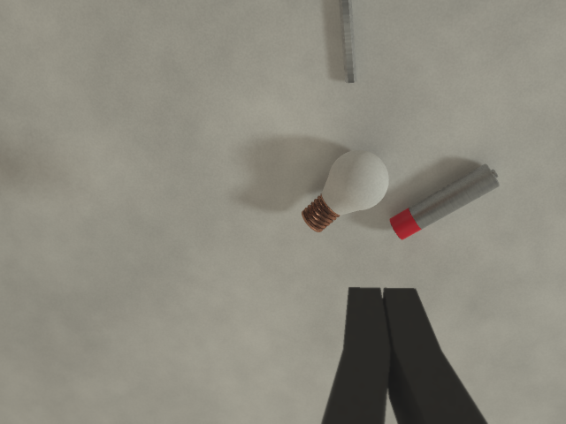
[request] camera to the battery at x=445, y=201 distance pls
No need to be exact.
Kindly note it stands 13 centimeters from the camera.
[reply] 13 centimeters
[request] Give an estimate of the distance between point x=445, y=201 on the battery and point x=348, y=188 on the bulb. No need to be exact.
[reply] Roughly 3 centimeters
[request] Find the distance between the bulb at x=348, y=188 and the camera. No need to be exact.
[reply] Roughly 12 centimeters
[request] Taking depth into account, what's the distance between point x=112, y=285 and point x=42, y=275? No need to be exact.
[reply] Roughly 3 centimeters
